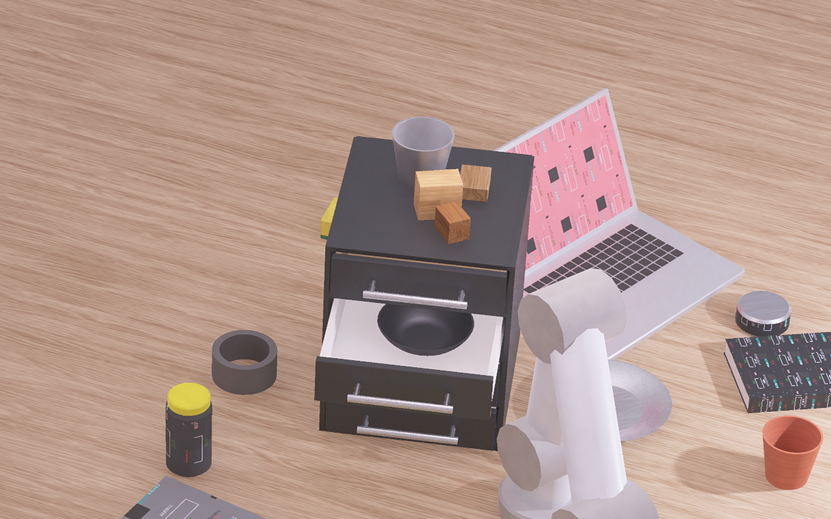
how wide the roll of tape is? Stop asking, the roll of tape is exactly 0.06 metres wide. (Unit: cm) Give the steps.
Actual size = 6.0 cm (as stated)
There's nothing to calculate: the width is 6.0 cm.
